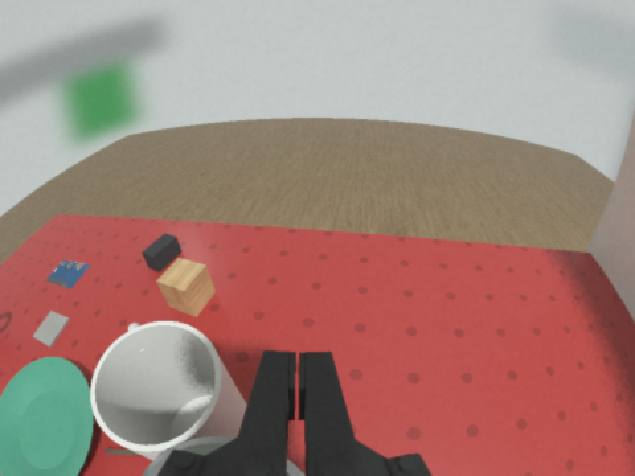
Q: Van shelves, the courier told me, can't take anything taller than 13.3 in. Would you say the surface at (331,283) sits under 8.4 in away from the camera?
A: No
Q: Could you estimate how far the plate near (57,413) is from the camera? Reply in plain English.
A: The depth of the plate near (57,413) is 5.6 in.
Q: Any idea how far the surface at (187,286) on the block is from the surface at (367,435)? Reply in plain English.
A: The surface at (187,286) on the block and the surface at (367,435) are 8.1 in apart.
